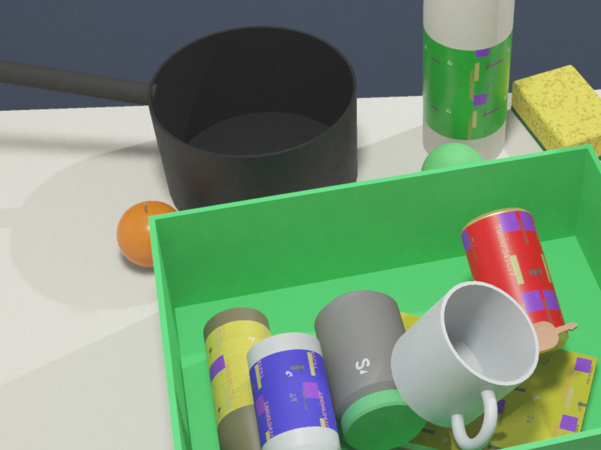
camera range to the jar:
92 cm
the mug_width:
11.7 cm
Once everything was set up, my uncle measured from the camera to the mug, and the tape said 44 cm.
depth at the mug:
44 cm
